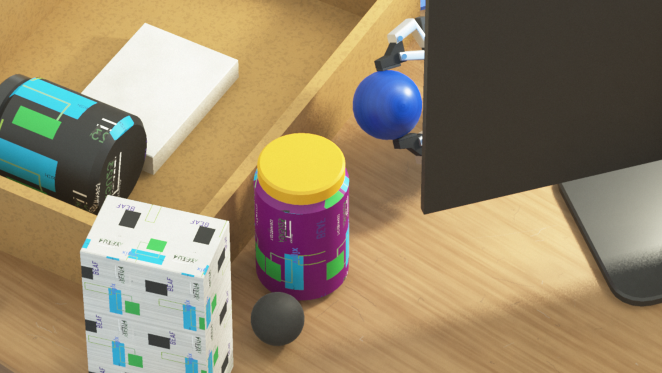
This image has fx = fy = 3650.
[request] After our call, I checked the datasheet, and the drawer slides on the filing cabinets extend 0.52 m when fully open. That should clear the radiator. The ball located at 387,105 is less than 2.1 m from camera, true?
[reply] no
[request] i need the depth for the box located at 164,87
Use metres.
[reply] 3.07 m
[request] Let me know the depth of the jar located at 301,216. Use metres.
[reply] 2.86 m
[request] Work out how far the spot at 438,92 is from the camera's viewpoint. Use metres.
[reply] 2.8 m
